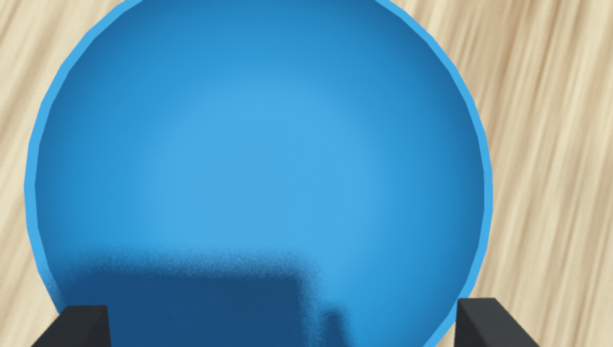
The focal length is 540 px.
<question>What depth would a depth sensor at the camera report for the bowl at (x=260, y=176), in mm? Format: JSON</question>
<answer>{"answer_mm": 203}</answer>
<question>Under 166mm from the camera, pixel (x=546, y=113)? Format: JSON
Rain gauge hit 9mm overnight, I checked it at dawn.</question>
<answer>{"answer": false}</answer>
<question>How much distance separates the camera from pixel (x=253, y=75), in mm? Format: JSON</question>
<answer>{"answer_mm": 205}</answer>
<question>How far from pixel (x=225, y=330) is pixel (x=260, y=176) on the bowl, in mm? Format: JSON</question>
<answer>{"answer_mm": 56}</answer>
